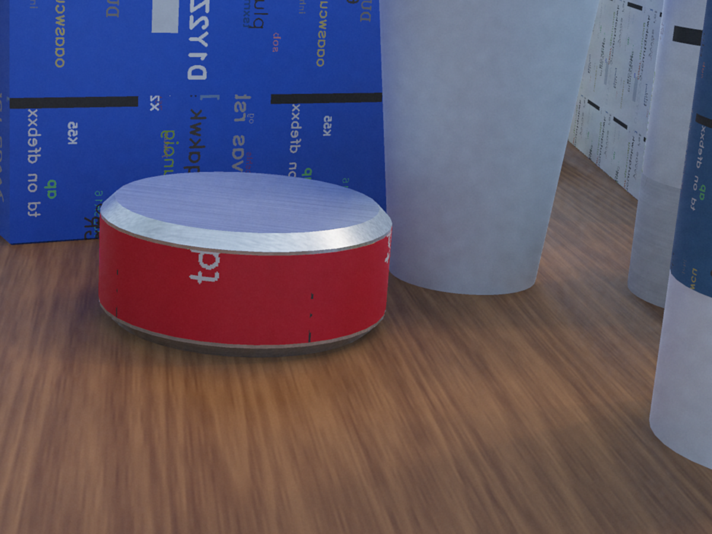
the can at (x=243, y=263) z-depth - 34.9cm.
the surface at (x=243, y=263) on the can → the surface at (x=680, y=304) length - 11.3cm.
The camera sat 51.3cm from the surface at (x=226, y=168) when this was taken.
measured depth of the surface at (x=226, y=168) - 51.3cm.
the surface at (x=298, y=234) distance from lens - 37.5cm.
